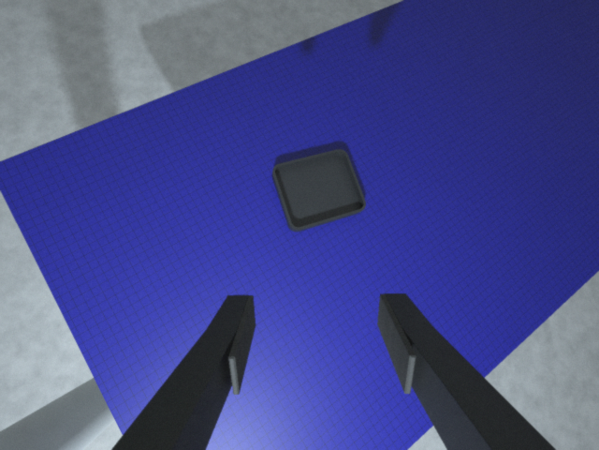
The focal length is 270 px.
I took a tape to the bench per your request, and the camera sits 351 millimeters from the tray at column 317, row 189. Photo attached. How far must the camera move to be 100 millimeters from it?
That comes to 251 millimeters.

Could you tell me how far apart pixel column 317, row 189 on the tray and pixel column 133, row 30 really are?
Straight line: 1374 millimeters.

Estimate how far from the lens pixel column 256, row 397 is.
The depth is 293 millimeters.

